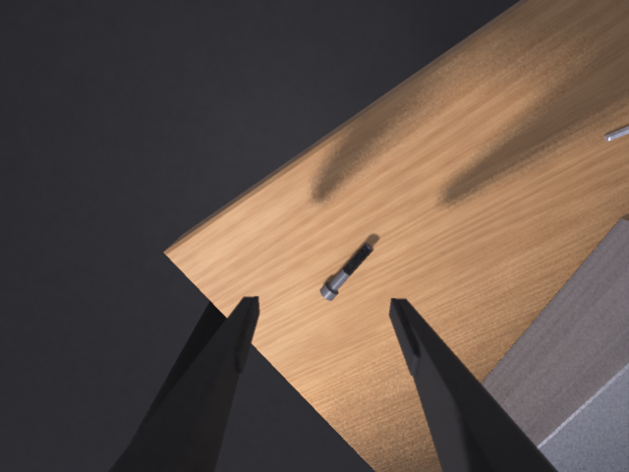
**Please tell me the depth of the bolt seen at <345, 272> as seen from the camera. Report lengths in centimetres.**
15.5 cm.

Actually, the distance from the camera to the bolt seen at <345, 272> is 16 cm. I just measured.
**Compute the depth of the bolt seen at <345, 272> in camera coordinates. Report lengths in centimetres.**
16 cm.

